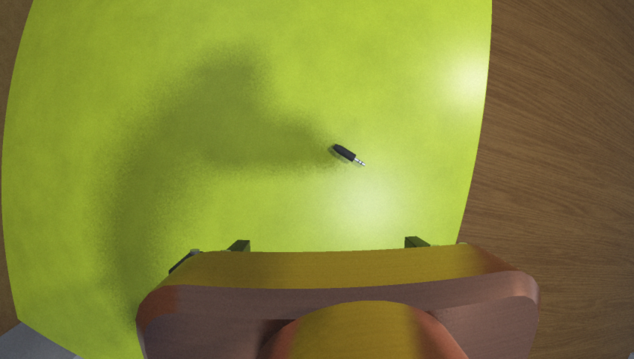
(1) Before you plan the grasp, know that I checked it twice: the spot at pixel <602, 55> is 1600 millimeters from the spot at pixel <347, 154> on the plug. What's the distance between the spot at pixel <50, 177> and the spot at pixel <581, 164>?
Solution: 1682 millimeters.
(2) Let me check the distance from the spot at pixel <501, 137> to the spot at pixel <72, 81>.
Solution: 1202 millimeters.
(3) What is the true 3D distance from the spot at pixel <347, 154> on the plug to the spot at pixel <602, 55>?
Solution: 1600 millimeters.
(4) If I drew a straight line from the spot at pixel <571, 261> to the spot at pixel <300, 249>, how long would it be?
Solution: 1417 millimeters.
